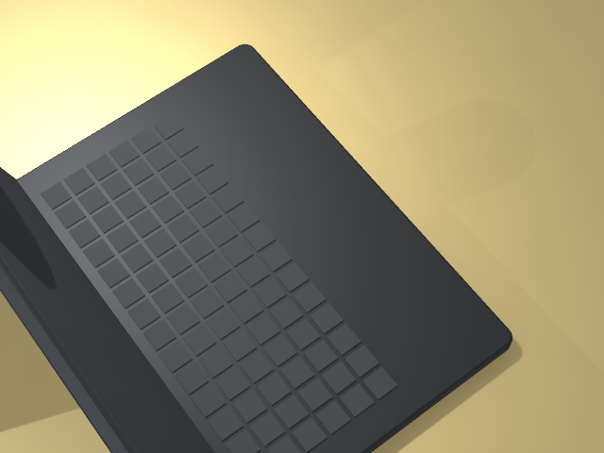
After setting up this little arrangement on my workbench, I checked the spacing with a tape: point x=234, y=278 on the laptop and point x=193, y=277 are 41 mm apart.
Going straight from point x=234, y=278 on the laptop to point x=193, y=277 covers 41 mm.
